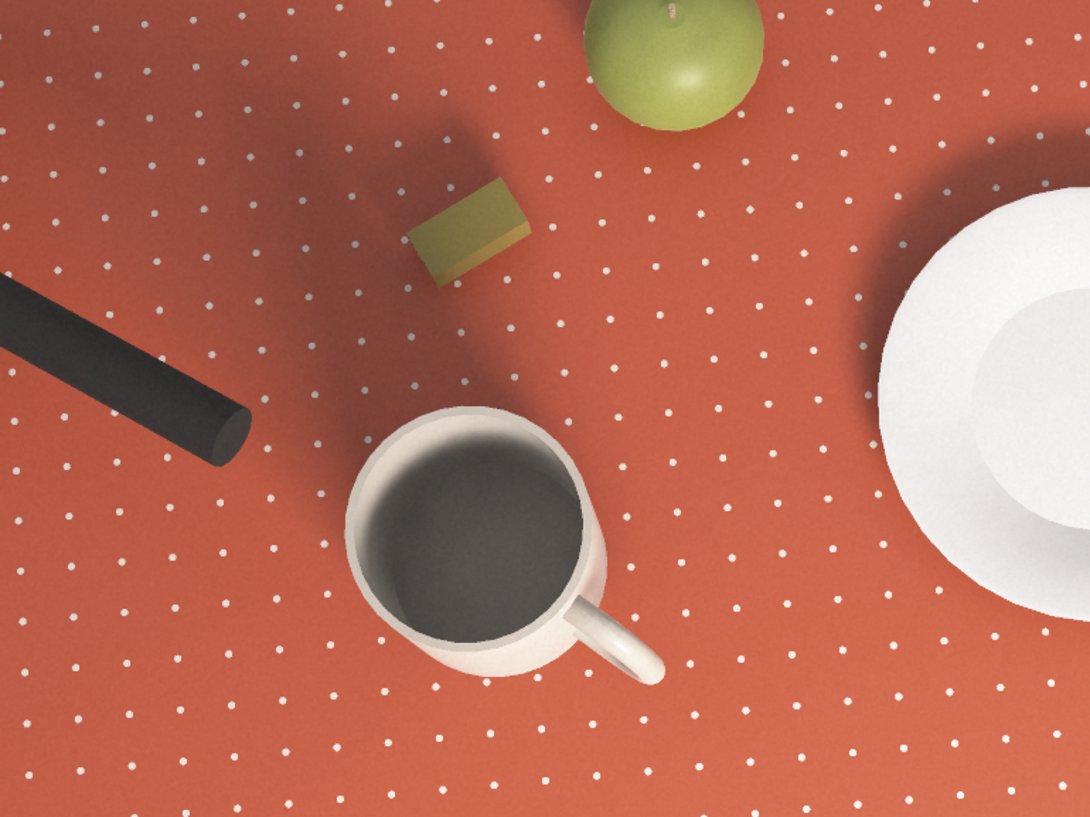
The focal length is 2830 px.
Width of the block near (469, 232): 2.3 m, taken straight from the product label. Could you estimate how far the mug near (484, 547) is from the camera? about 103.8 cm
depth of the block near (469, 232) about 104.4 cm
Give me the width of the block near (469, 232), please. About 2.3 cm, going by the photo. Is 2.3 m a typo?
